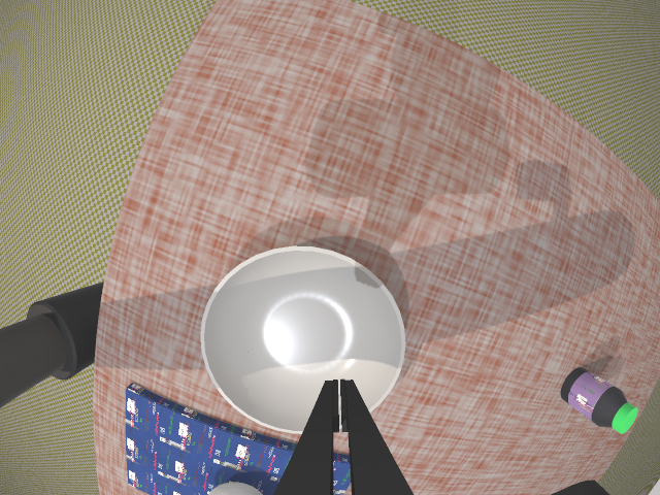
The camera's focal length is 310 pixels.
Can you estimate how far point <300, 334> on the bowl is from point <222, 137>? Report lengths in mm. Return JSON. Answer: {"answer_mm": 173}
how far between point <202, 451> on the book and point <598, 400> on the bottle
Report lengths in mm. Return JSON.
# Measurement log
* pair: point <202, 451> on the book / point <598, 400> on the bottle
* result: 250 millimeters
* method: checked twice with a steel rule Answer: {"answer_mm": 250}
